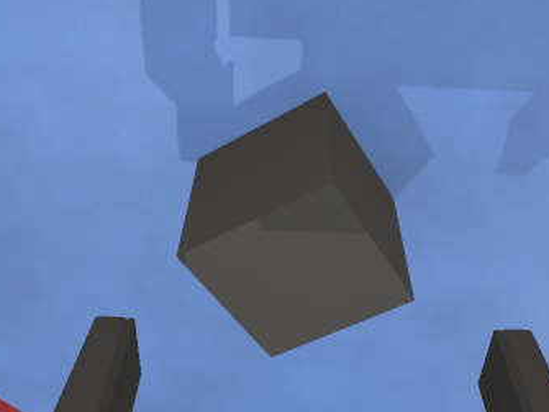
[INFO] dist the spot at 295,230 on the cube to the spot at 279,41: 5 cm
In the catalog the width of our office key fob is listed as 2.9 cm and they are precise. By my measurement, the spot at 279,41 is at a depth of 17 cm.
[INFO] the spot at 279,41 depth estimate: 17 cm
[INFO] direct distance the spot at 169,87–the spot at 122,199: 4 cm
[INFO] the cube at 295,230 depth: 15 cm
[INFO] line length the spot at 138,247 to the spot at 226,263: 6 cm
